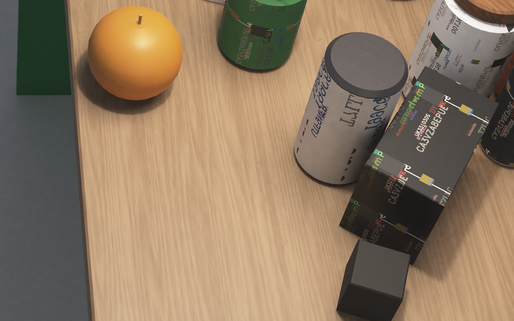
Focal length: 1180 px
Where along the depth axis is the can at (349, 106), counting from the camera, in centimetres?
89.4 cm.
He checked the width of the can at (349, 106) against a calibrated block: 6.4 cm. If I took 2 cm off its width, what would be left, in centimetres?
4.4 cm.
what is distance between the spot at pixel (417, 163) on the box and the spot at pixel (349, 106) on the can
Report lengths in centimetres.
6.7 cm.
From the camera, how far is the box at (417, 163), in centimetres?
89.4 cm.
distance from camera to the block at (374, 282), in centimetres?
87.7 cm.
